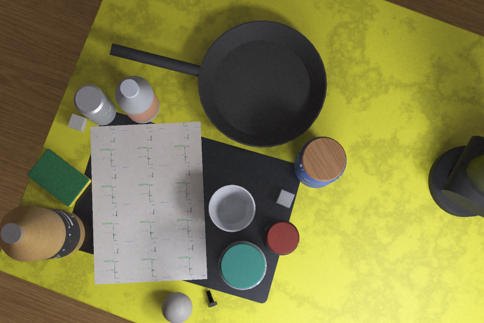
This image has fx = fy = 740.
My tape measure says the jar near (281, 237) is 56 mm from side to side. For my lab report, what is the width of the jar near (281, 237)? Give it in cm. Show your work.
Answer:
Real size: about 5.6 cm, as given
No estimate is needed, so the answer is 5.6 cm.
